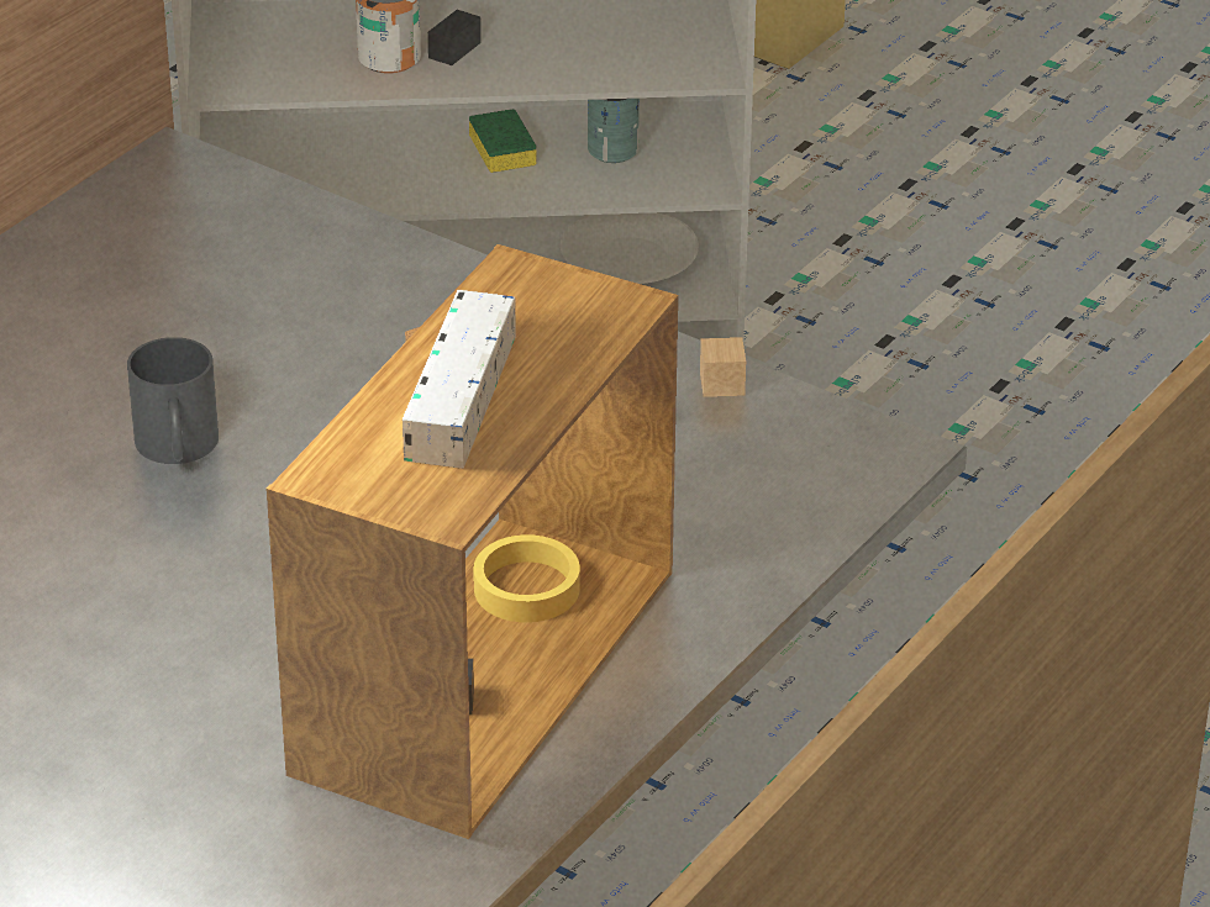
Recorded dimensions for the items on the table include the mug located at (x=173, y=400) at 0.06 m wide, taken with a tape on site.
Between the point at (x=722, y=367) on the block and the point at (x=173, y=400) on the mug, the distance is 0.41 m.
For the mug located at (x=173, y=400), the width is 0.06 m.
